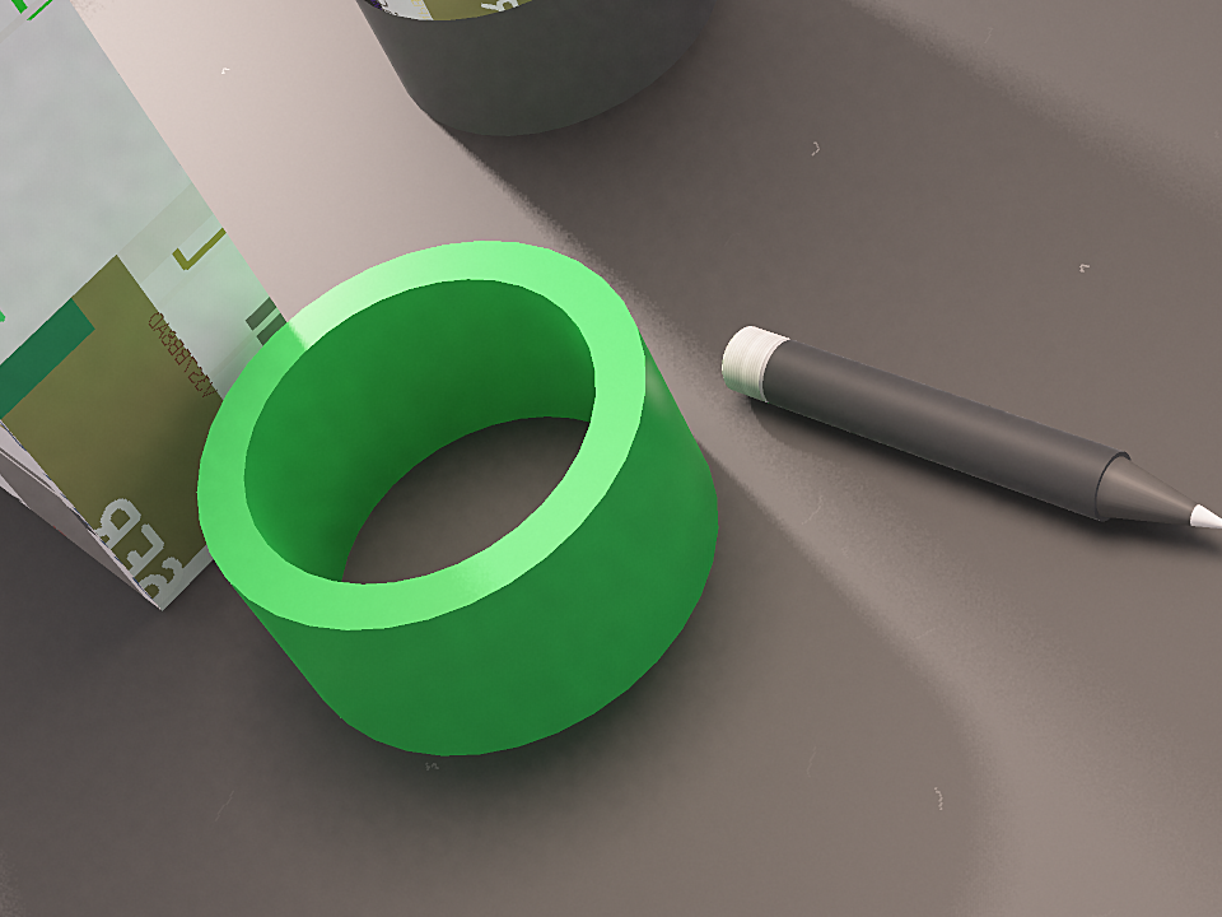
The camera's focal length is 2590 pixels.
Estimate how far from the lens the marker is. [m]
0.52 m
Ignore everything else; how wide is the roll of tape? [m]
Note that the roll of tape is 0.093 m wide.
0.093 m
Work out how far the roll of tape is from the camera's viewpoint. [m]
0.567 m
